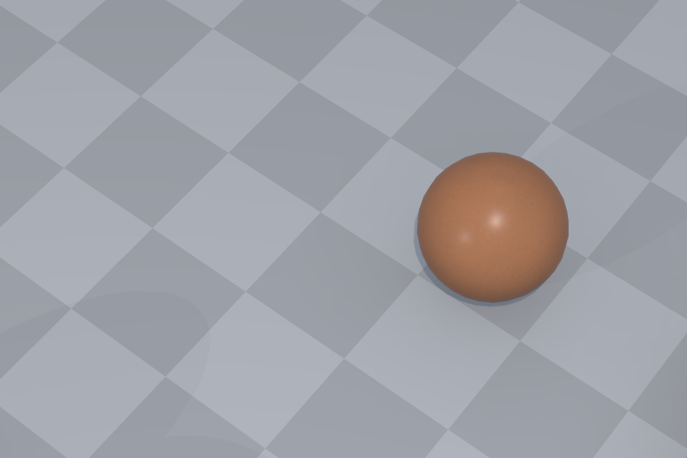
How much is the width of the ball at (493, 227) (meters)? 0.042 metres
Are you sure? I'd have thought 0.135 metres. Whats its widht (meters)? 0.042 metres
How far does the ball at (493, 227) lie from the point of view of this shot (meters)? 0.425 metres
